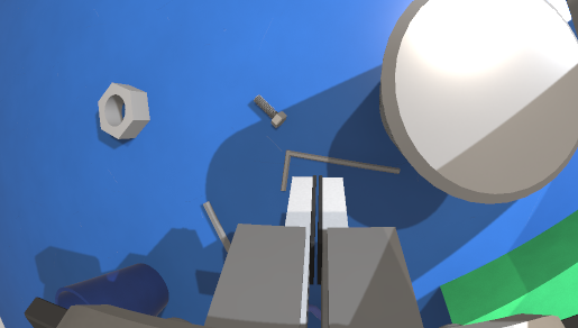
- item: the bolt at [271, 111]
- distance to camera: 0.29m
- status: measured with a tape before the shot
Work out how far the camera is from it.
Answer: The range from the camera to the bolt at [271, 111] is 0.29m.
